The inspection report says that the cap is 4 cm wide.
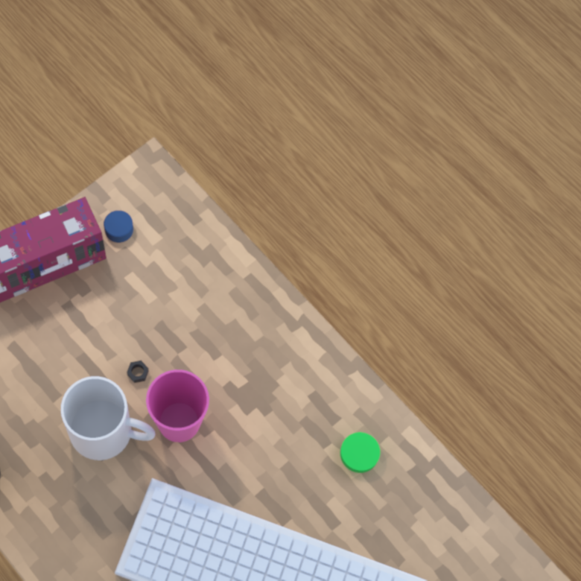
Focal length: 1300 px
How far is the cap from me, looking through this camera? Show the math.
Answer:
Real size = 4.0 cm (from the question)
Edges: (343, 444), (377, 461)
Size in pixels = √((377 - 343)² + (461 - 444)²) = 38 px
Depth = focal length · real size / size in pixels = 1300 · 4.0 / 38 = 136.8 cm
